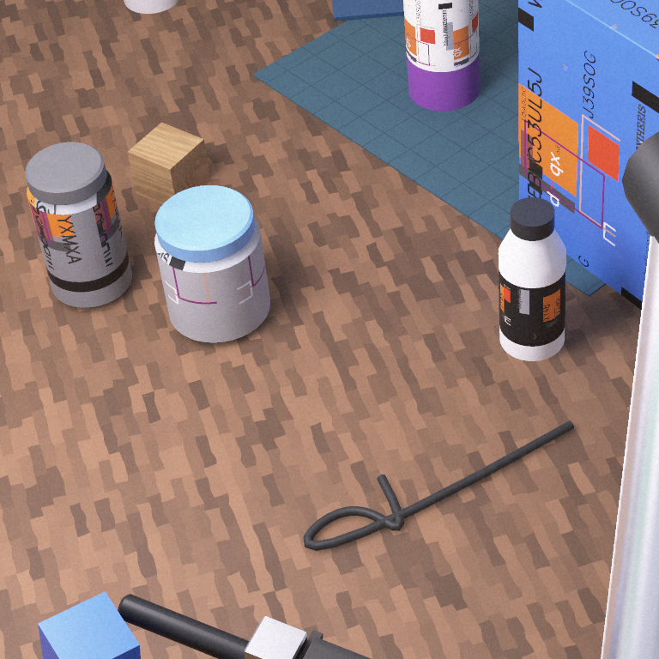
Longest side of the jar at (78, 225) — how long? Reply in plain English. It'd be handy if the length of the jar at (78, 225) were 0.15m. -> I'd say 0.12m.
